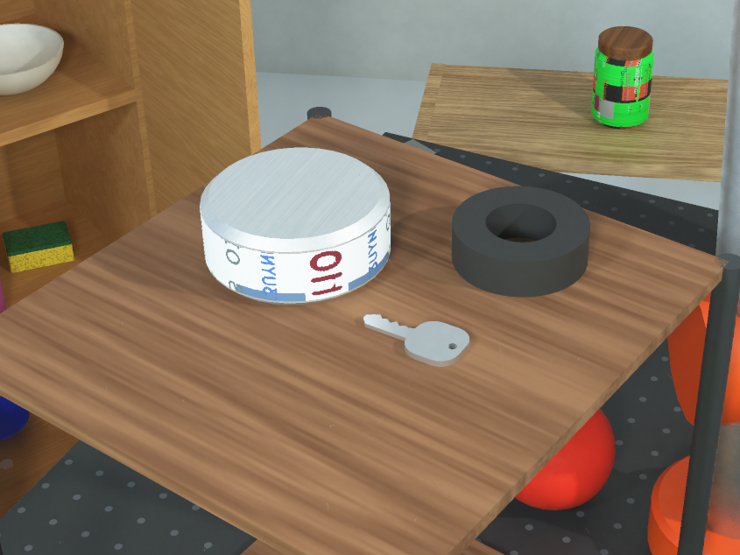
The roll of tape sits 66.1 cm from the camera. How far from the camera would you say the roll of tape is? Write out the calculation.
Depth ≈ 66.1 cm (given)
There's nothing to calculate: the depth is 66.1 cm.
